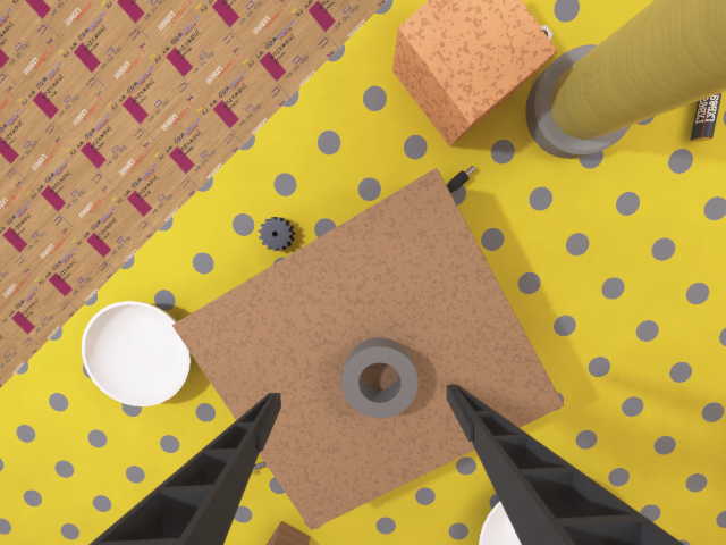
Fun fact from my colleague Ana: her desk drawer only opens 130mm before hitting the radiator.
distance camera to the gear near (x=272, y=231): 302mm
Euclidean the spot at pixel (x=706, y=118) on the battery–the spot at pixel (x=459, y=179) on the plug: 219mm
